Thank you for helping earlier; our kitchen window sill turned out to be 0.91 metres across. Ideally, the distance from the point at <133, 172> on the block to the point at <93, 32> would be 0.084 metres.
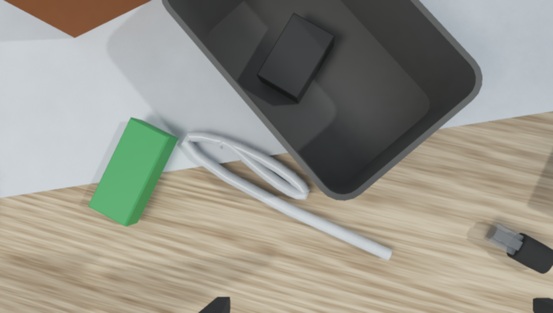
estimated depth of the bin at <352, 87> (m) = 0.228
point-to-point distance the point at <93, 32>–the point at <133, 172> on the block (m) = 0.098
